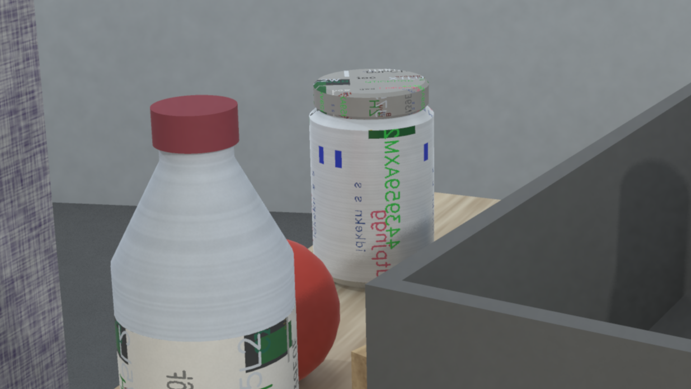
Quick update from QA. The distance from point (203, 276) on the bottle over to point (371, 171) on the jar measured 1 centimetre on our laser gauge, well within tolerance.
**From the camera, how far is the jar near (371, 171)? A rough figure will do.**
approx. 77 centimetres

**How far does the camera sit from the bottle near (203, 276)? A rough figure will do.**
approx. 46 centimetres

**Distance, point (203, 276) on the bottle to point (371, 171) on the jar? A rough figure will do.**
1 centimetre can't be right. It looks like about 32 centimetres.

